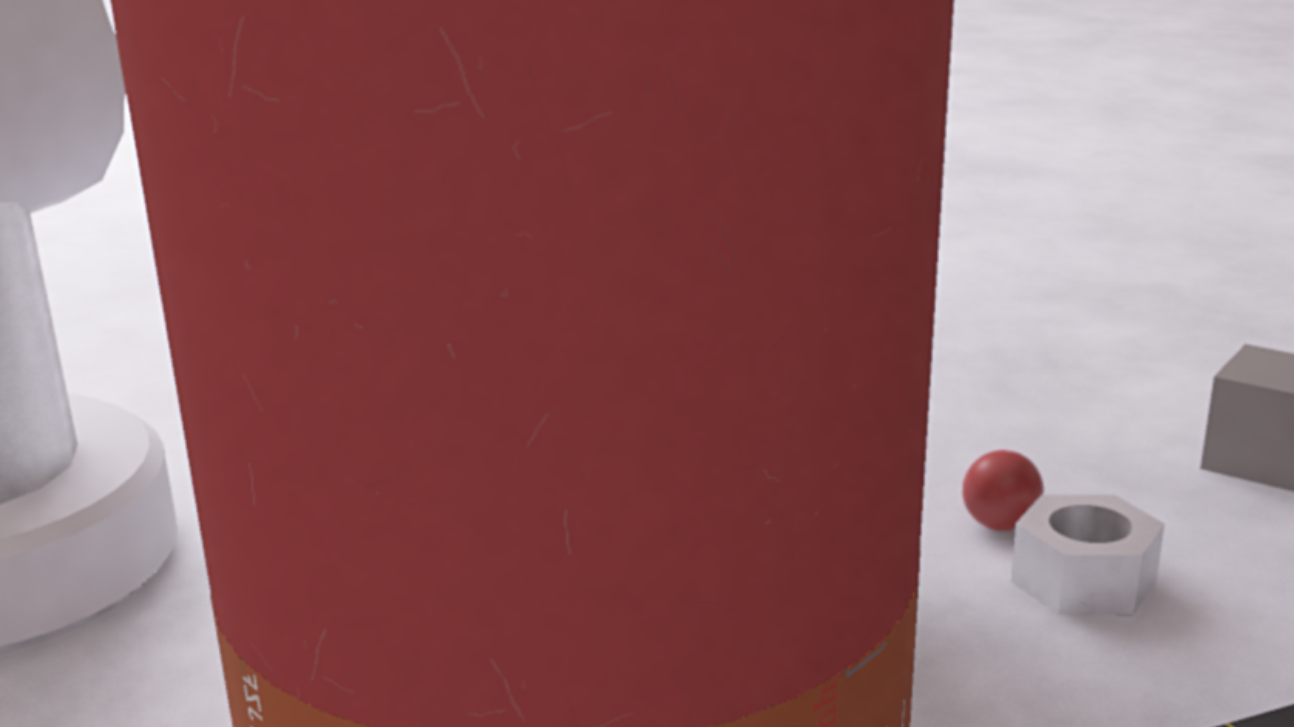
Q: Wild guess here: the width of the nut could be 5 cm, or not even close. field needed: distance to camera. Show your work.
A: True span: about 4.3 cm
Opposite edges: (1013, 554), (1160, 554)
Span in pixels = 1160 - 1013 = 147 px
Focal length: about 1660 px
Depth = focal length * true span / span in pixels = 1660 * 4.3 / 147 = 48.6 cm
